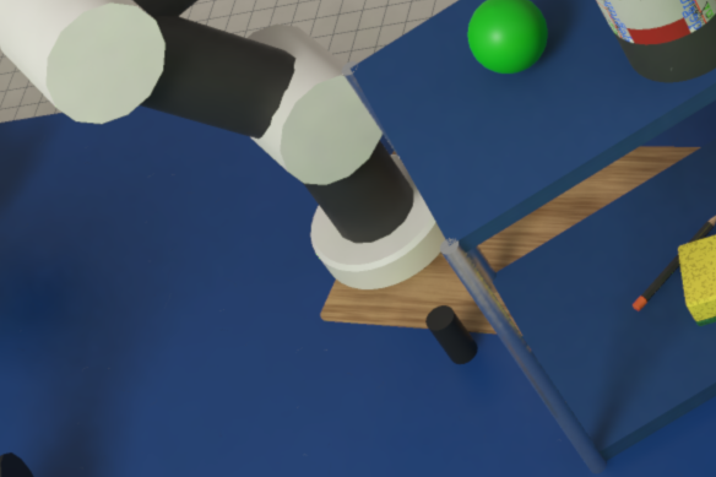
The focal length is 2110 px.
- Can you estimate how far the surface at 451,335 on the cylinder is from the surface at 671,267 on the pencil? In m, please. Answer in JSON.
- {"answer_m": 0.19}
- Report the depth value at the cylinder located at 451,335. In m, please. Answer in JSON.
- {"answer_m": 1.75}
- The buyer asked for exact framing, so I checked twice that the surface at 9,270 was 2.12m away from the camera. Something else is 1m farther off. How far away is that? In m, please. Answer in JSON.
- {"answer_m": 3.12}
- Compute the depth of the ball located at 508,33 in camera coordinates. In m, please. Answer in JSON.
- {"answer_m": 1.49}
